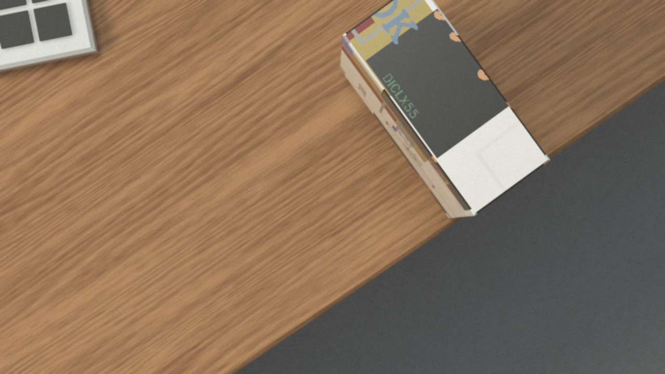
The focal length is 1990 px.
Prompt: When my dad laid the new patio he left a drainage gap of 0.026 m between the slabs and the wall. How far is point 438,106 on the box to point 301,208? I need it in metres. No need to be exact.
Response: Roughly 0.19 m.

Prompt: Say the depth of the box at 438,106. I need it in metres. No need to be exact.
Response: Looks like 0.81 m.

